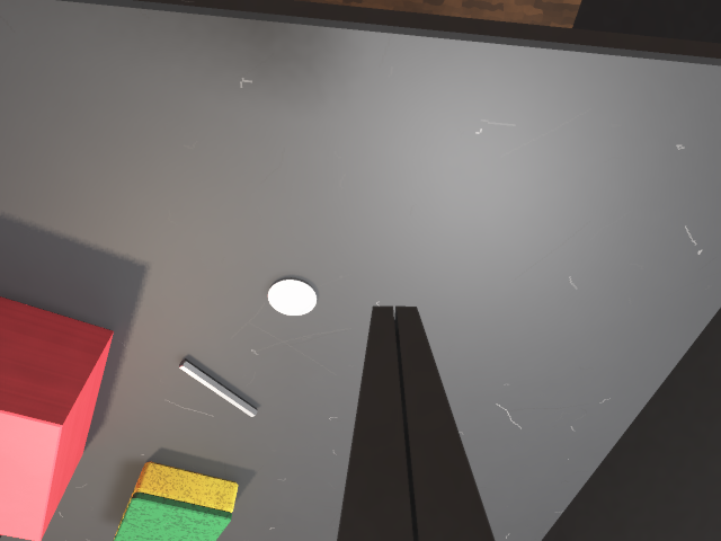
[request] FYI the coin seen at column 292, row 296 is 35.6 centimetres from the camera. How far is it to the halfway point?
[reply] It works out to 17.8 centimetres.
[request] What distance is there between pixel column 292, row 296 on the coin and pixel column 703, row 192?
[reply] I get 27.5 centimetres.
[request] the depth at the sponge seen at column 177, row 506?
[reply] It's 48.8 centimetres away.
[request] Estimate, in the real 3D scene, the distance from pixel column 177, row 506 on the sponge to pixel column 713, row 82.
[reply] 54.9 centimetres
